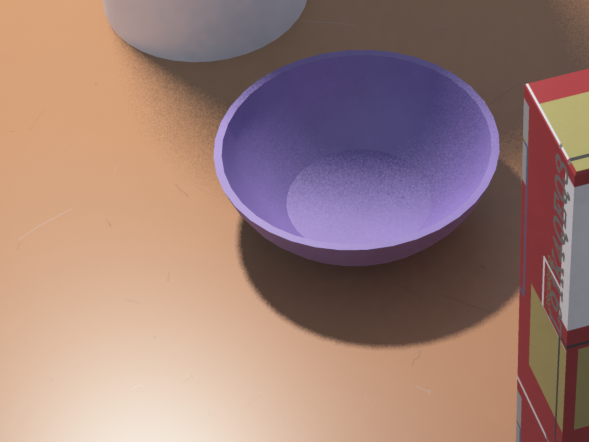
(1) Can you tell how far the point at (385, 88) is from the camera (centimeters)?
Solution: The depth is 84.7 centimeters.
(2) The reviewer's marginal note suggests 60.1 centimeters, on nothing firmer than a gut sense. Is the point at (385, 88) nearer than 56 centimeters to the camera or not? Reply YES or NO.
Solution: NO
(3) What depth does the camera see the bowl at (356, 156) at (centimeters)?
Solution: I'd estimate 84.6 centimeters.
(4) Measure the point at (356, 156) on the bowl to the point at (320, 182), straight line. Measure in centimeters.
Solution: It comes to 2 centimeters.
